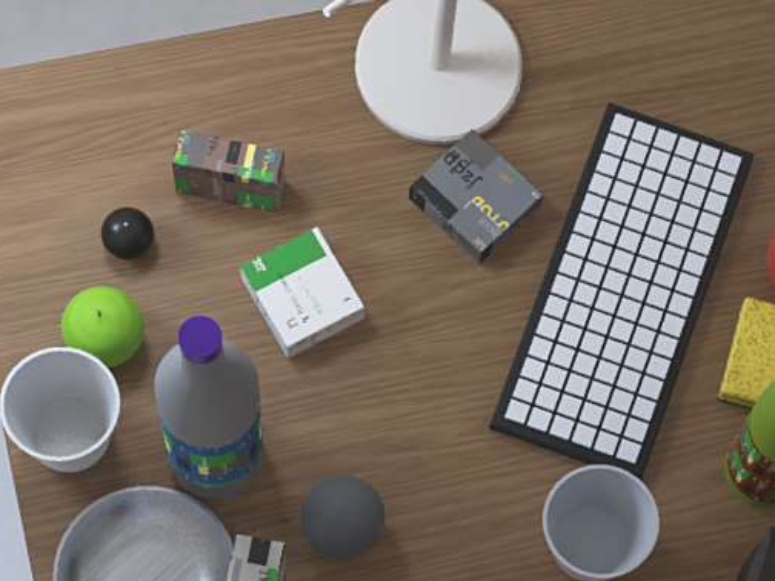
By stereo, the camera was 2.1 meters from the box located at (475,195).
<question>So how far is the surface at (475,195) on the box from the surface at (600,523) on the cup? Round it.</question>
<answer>It comes to 0.3 meters.</answer>
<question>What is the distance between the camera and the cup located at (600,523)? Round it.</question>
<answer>The camera is 2.1 meters from the cup located at (600,523).</answer>
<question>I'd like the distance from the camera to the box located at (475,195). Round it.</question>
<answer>Using the given value, 2.1 meters.</answer>
